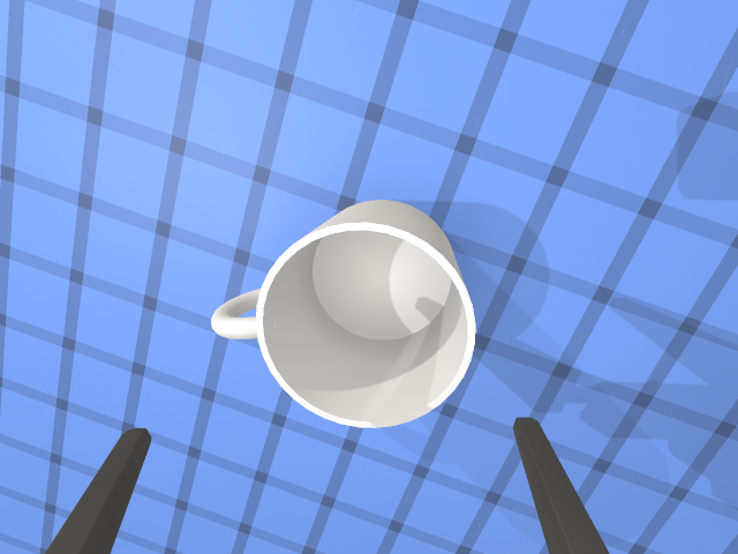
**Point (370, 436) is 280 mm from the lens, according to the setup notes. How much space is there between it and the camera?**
280 mm

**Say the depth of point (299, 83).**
roughly 223 mm

